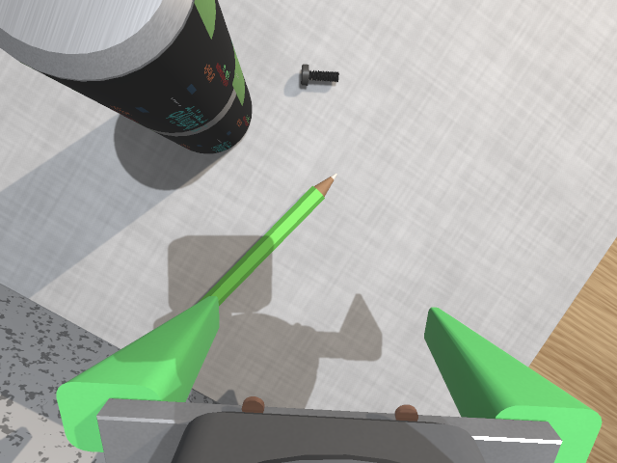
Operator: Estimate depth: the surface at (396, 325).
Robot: 225 mm or so.
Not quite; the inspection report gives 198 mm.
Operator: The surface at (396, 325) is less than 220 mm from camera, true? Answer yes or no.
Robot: Yes.
